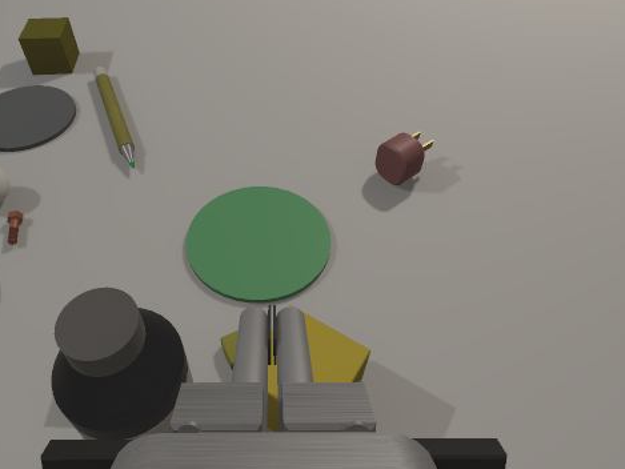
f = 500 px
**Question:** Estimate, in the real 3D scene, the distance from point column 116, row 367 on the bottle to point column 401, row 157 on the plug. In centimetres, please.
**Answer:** Approximately 25.3 centimetres.

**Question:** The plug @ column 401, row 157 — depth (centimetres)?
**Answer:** Approximately 36.6 centimetres.

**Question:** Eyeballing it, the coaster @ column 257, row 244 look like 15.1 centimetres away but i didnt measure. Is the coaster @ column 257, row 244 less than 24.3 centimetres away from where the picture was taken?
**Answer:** No.

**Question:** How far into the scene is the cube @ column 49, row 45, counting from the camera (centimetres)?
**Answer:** Approximately 43.9 centimetres.

